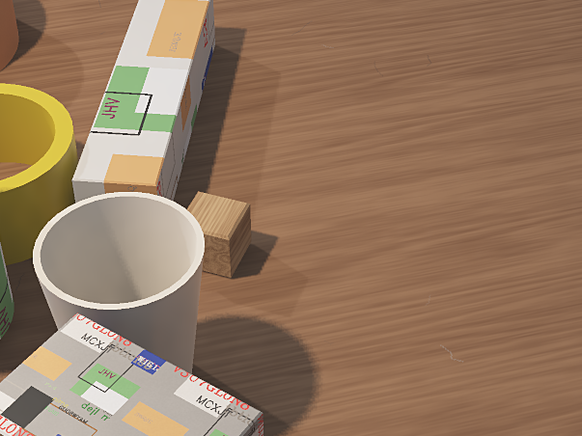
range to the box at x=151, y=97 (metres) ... 0.65
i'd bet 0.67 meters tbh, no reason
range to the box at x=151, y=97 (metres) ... 0.65
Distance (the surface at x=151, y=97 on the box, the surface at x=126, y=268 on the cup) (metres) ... 0.14
